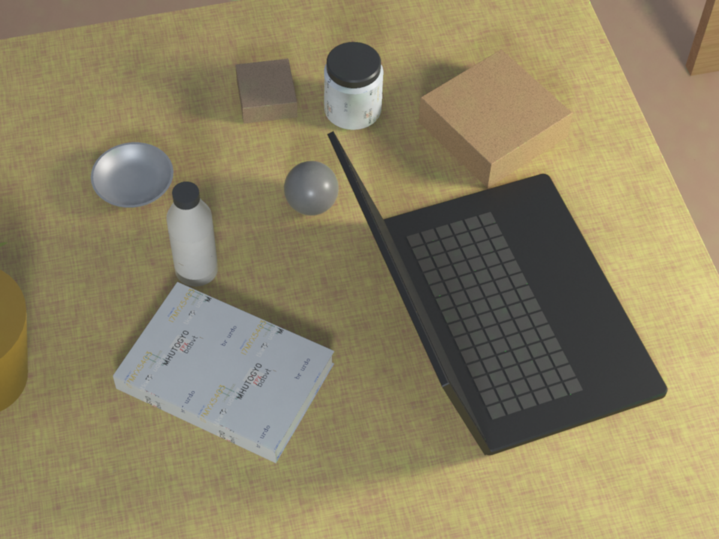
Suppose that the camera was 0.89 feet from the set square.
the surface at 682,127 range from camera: 9.5 feet
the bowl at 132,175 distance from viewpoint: 5.6 feet
